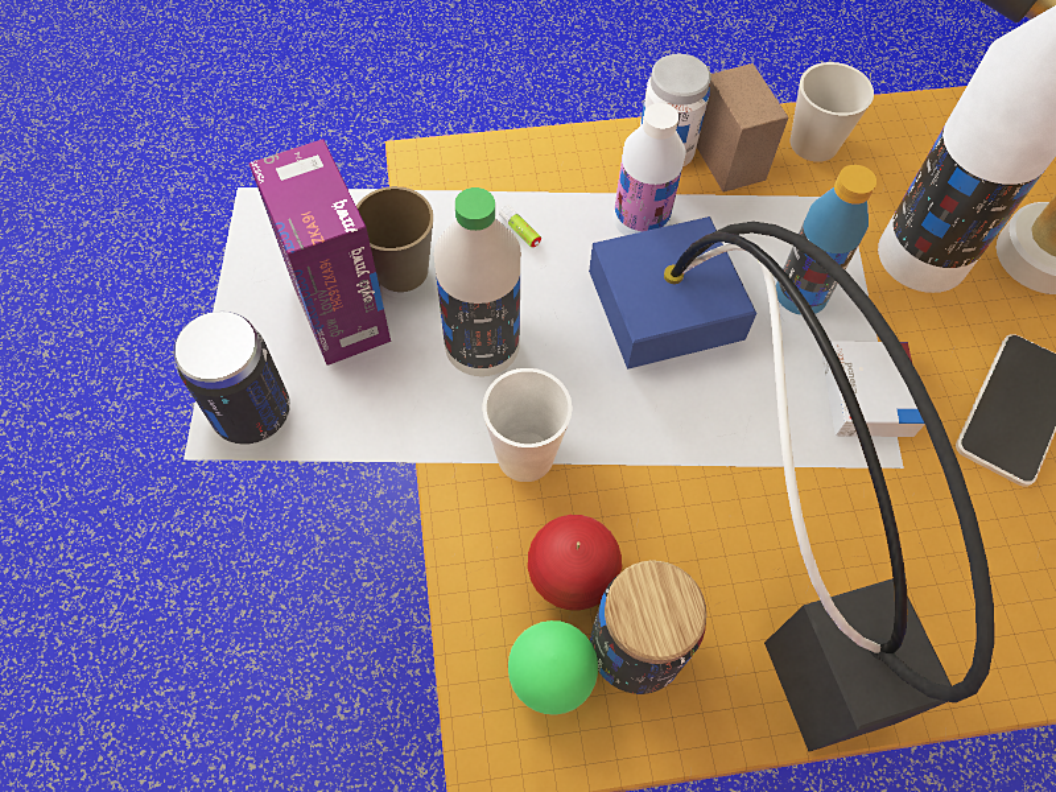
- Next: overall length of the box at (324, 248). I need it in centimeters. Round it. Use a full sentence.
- Along its longest axis, the box at (324, 248) measures 19 cm.
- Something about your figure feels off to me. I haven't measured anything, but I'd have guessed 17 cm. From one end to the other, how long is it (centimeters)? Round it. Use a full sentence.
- The true length of the box at (324, 248), not its pixel size, is 19 cm.
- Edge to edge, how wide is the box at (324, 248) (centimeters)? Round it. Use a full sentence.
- Width-wise, the box at (324, 248) comes in at 7 cm.
